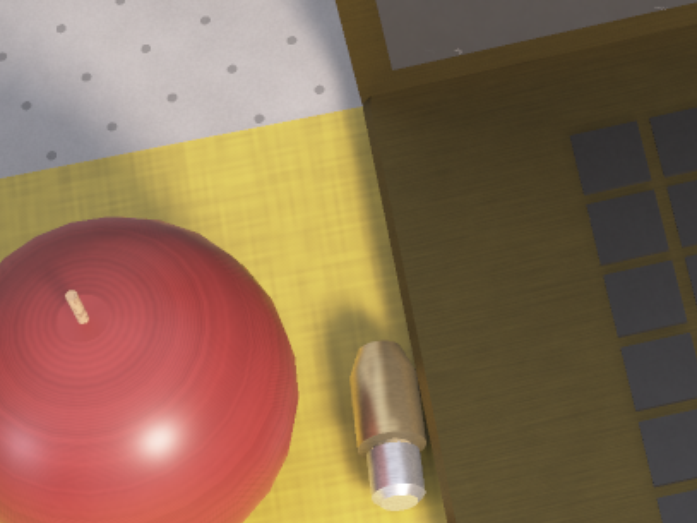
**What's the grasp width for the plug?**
~0.015 m

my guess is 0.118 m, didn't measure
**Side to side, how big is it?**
~0.015 m

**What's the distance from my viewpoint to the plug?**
~0.608 m

